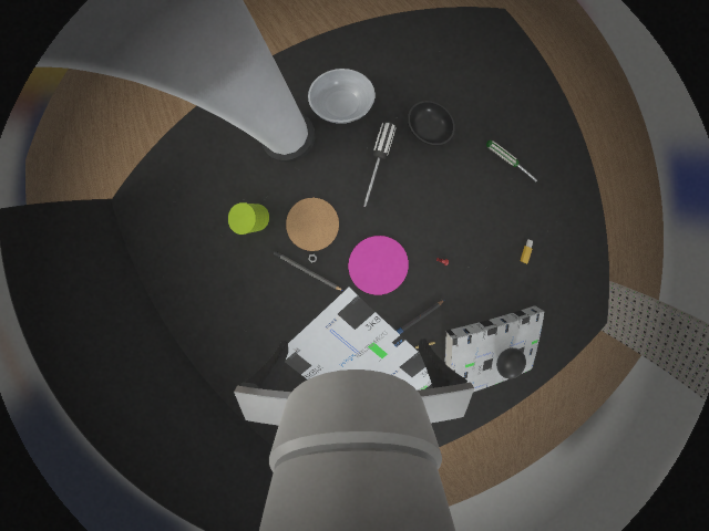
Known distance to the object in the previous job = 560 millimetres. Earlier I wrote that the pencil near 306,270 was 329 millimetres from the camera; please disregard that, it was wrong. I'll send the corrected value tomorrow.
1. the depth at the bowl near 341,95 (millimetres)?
329
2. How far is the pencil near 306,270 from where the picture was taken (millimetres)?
391
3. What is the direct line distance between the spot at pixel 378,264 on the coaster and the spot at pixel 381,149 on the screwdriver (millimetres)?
190
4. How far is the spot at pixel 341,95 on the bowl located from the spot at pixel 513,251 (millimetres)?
441
